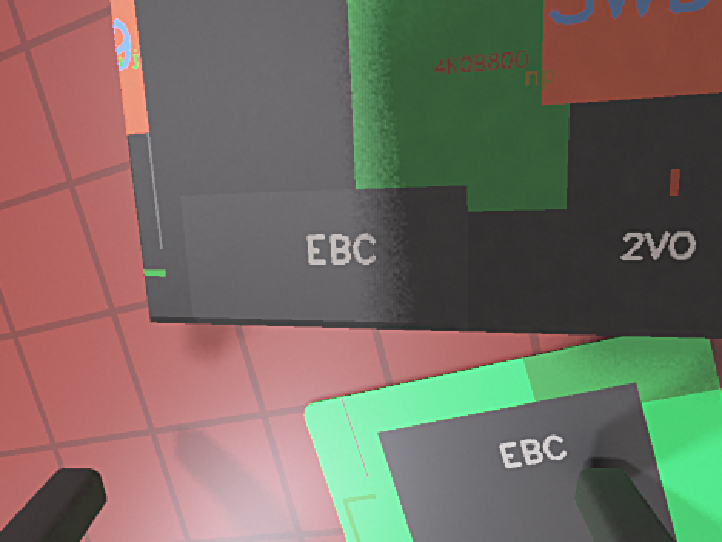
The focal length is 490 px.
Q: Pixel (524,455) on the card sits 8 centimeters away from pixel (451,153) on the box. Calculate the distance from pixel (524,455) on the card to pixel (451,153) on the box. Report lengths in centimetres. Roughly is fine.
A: Straight line: 8 centimeters.
